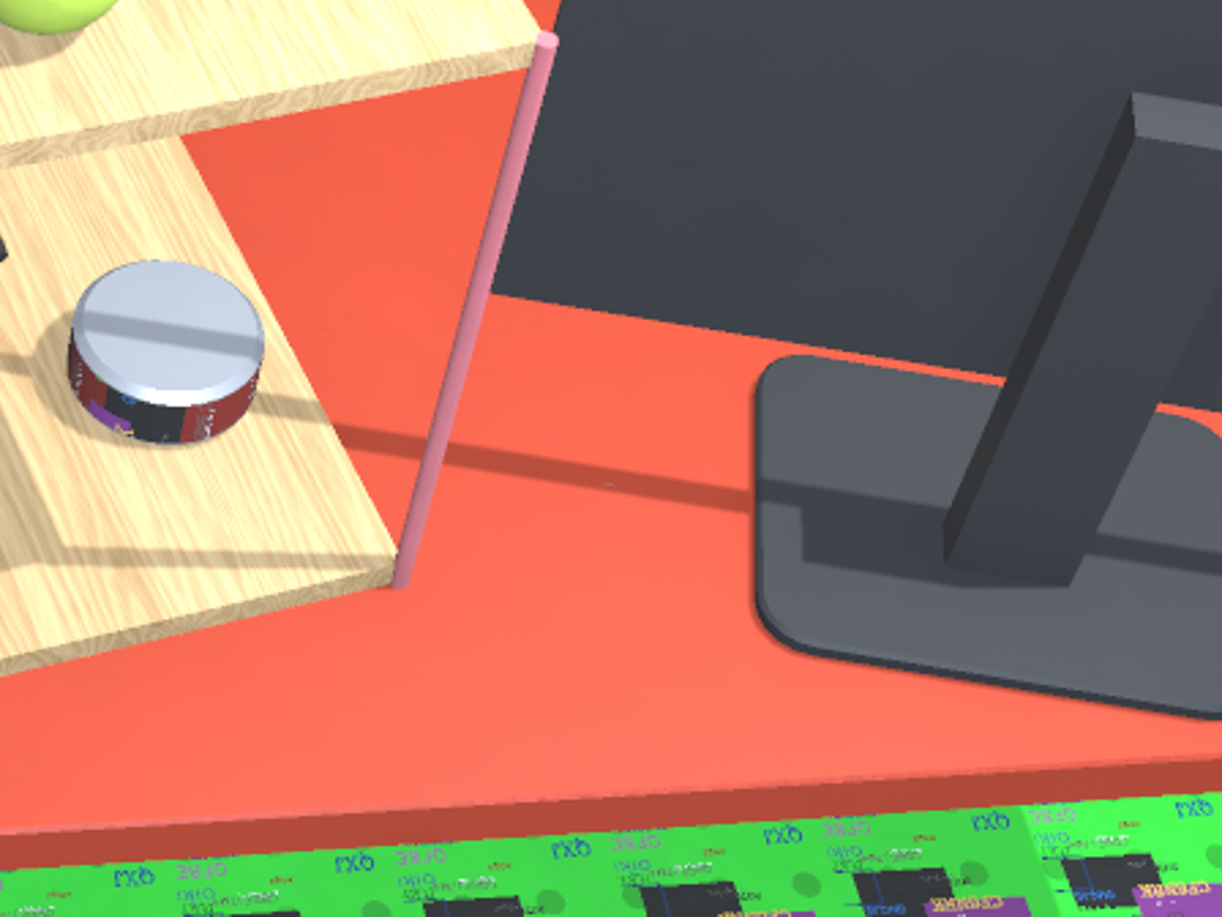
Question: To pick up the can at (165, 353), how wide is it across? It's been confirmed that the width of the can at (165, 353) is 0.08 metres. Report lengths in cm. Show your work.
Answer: True size ≈ 8.0 cm (your figure)
No estimate is needed, so the answer is 8.0 cm.
